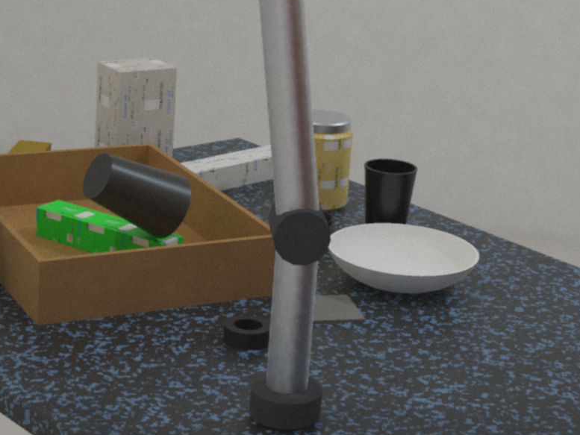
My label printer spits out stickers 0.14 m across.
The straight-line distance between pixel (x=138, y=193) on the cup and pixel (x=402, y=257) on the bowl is 0.37 m.
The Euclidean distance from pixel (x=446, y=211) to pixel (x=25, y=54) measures 1.56 m.
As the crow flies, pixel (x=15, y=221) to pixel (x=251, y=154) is 0.41 m.
